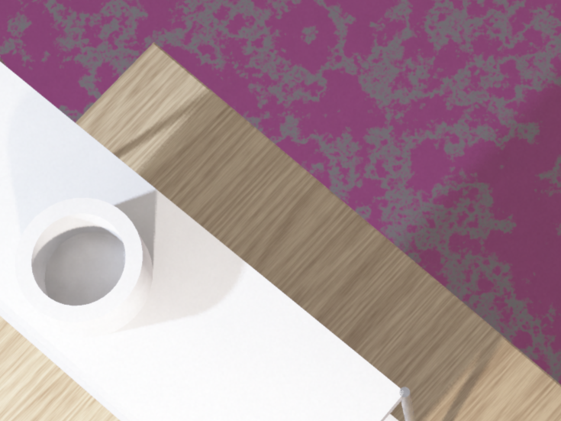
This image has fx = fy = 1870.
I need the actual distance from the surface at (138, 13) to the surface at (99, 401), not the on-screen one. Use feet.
4.2ft
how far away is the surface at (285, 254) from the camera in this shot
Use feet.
6.1ft
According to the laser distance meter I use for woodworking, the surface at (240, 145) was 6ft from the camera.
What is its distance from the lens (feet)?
6ft
